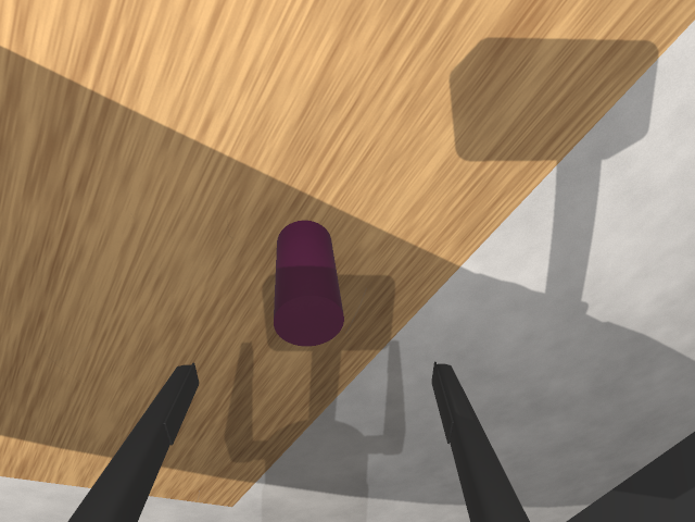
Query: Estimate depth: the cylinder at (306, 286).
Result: Maybe 161 mm.
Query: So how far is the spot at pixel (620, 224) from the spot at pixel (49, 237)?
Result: Just about 317 mm.
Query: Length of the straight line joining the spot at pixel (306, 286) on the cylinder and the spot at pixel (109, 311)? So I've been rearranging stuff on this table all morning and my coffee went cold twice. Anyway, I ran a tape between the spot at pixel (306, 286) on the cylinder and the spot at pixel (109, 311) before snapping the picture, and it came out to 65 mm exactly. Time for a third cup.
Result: Based on your figure, 65 mm.
